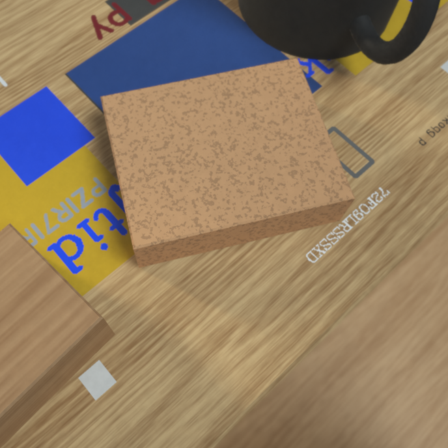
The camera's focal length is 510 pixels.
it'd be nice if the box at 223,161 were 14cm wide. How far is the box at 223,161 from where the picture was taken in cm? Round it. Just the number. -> 21
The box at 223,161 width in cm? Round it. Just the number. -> 9
